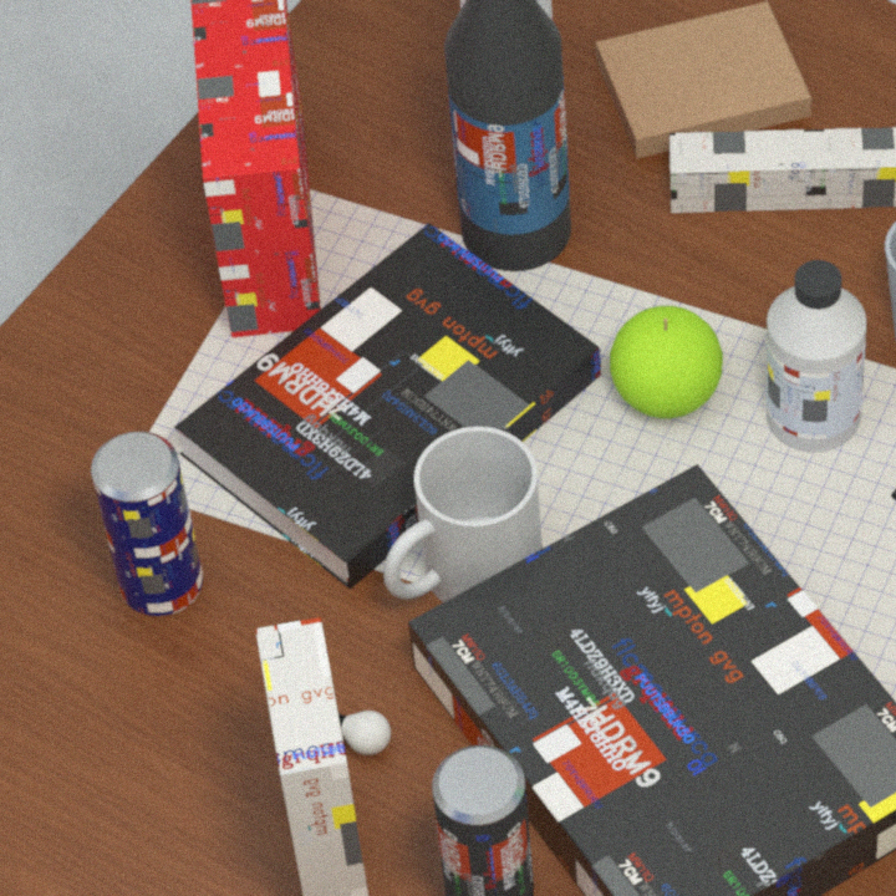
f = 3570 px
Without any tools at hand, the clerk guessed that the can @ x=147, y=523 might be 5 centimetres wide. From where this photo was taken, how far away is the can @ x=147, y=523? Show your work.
Actual size: about 5.2 cm
Opposite edges: (106, 533), (190, 514)
Size in pixels = sqrt((190 - 106)^2 + (533 - 514)^2) = 86 px
Distance from the camera = focal length * actual size / size in pixels = 3570 * 5.2 / 86 = 215.9 cm
